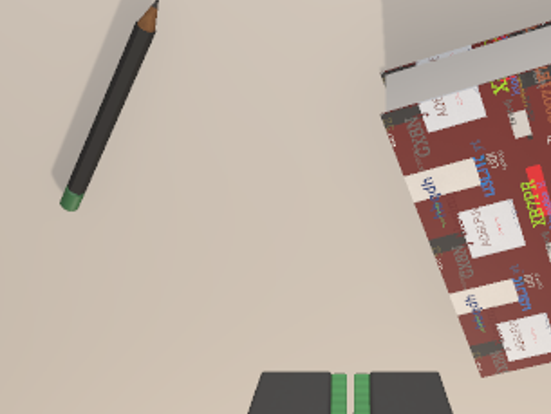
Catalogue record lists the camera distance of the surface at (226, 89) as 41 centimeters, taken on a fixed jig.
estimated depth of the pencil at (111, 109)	41.2 centimeters
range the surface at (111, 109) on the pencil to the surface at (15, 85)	4.3 centimeters
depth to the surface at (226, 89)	41 centimeters
